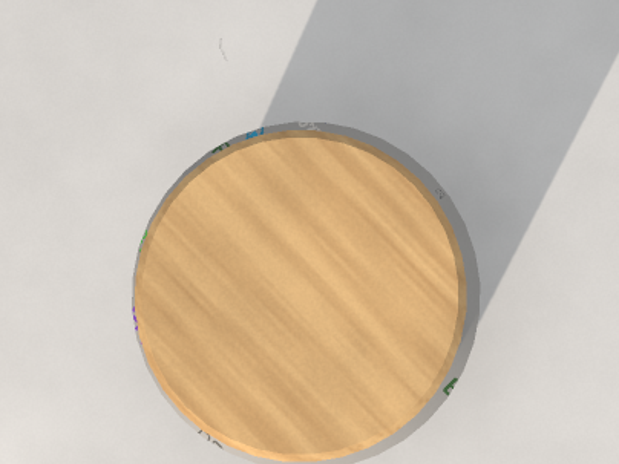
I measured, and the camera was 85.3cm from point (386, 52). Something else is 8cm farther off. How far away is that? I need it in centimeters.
That comes to 93.3cm.
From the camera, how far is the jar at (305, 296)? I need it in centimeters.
It's 65.3cm away.
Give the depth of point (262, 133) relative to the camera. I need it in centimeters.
The depth is 68cm.
